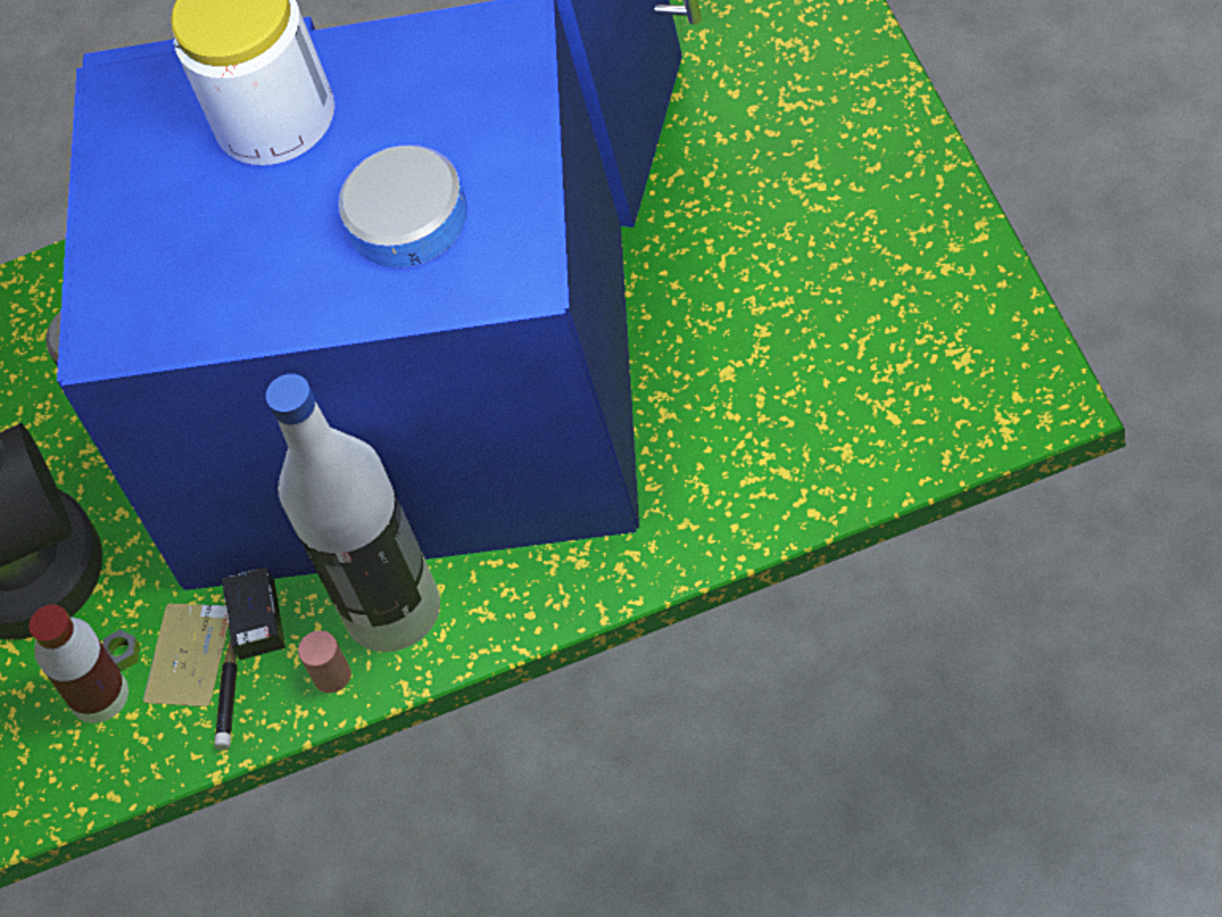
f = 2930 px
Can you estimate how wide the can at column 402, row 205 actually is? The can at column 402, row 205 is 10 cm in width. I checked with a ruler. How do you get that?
True size ≈ 10.0 cm (your figure)
Answer: 10.0 cm
